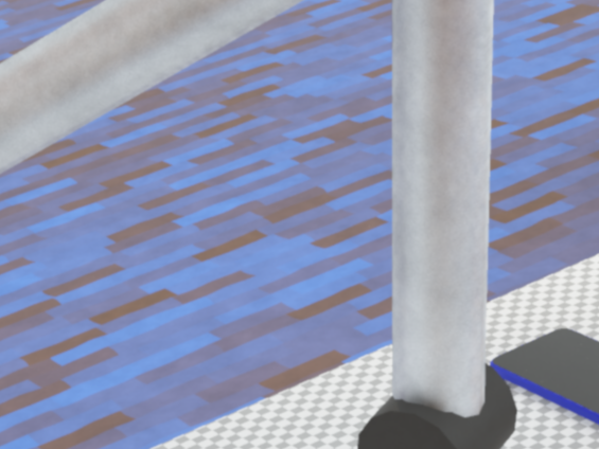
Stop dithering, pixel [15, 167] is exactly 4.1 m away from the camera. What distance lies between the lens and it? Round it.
That's 4.1 m.
